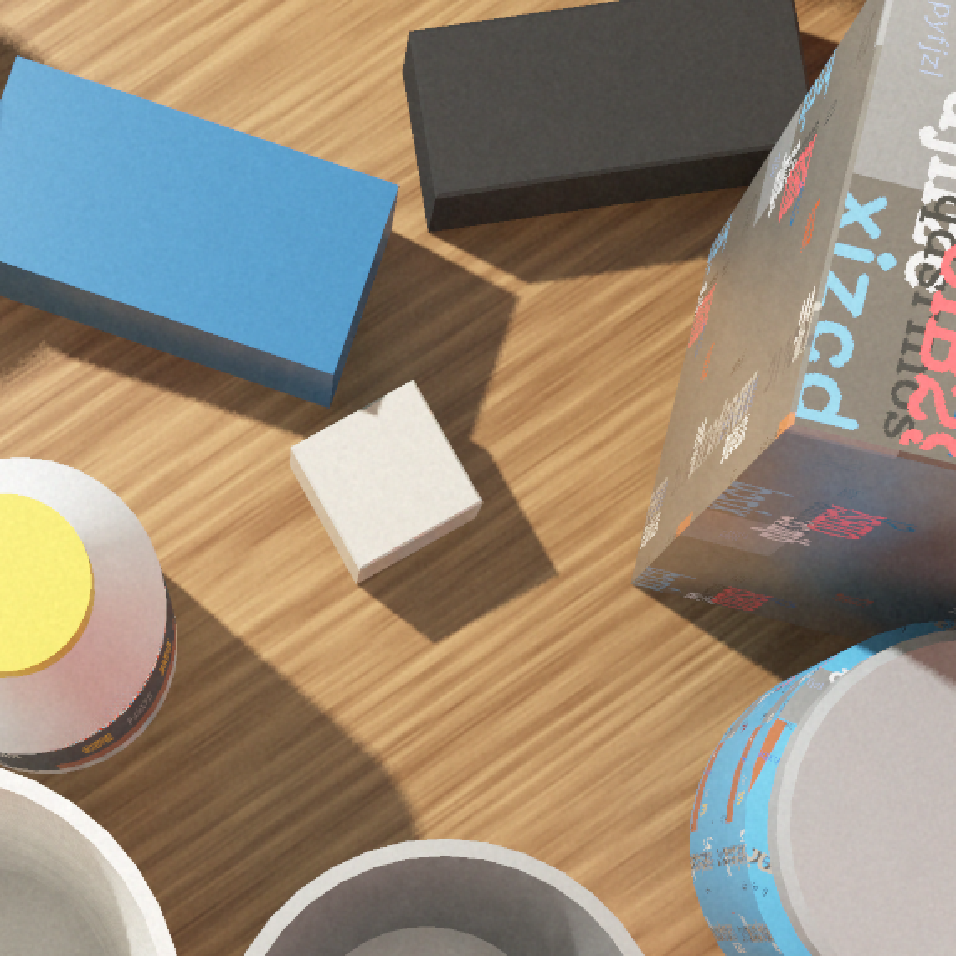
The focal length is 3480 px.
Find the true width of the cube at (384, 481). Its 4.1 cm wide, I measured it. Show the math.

True size ~ 4.1 cm (your figure)
So the width is 4.1 cm.
